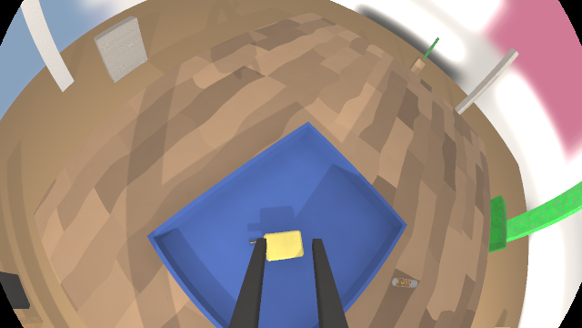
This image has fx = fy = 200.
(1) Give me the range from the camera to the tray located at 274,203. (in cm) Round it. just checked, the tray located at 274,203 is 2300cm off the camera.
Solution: That 2300cm doesn't fit this picture. I'd estimate 27cm.
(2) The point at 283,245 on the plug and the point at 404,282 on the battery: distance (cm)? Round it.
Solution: 21cm
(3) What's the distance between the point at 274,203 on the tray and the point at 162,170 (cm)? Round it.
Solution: 18cm
